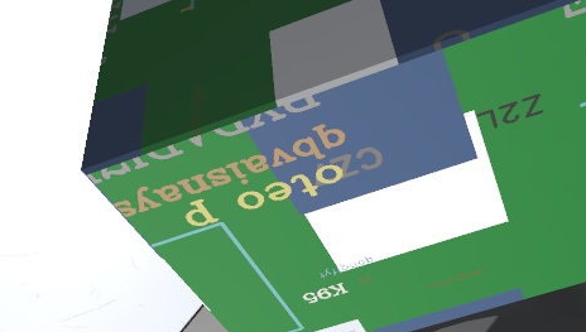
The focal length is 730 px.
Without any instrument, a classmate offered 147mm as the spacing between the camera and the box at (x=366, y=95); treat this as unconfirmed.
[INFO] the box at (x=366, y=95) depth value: 118mm
